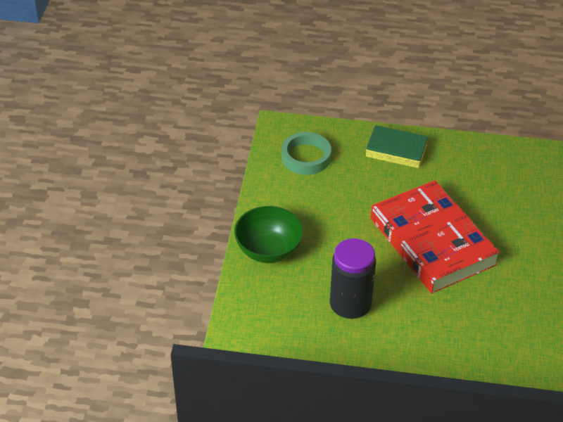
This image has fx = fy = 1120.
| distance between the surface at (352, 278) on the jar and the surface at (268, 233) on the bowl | 0.3 m |
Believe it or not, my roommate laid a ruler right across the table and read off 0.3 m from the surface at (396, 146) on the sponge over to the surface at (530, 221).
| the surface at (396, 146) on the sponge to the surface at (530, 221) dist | 0.3 m |
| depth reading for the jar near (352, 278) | 1.8 m |
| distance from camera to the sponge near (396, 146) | 2.2 m |
